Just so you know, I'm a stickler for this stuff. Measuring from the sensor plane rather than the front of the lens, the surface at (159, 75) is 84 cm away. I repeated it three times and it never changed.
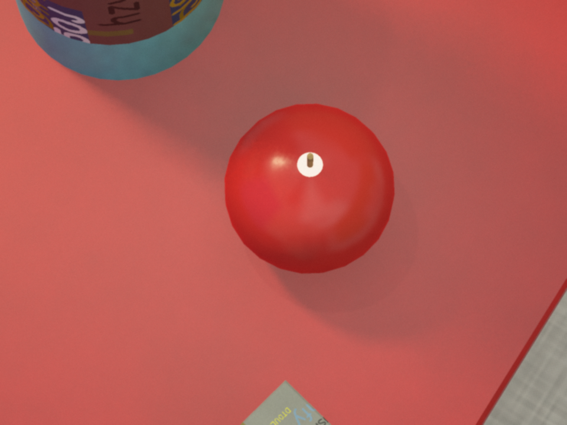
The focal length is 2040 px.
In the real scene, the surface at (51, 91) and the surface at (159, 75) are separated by 4 cm, point to point.
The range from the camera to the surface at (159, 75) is 84 cm.
